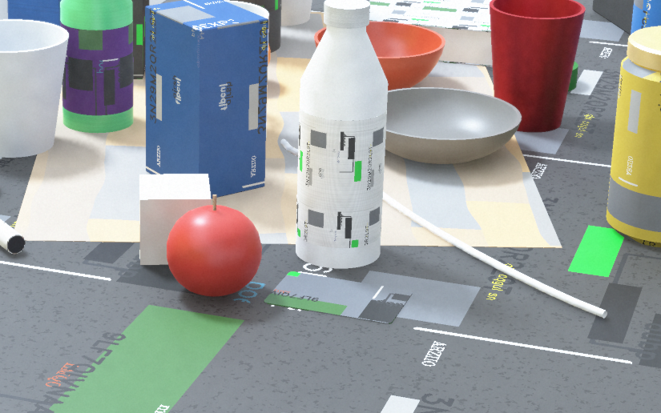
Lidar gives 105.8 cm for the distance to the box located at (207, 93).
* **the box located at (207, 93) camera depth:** 105.8 cm
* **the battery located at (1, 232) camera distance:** 100.1 cm
